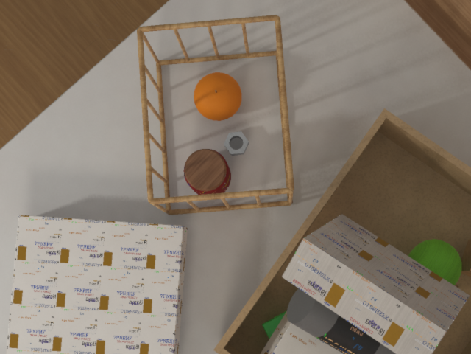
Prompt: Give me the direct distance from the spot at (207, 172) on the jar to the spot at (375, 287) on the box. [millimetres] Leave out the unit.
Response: 308

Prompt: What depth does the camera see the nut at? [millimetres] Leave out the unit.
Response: 1442

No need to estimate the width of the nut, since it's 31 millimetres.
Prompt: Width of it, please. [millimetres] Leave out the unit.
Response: 31

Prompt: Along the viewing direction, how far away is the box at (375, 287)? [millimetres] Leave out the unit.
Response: 1158

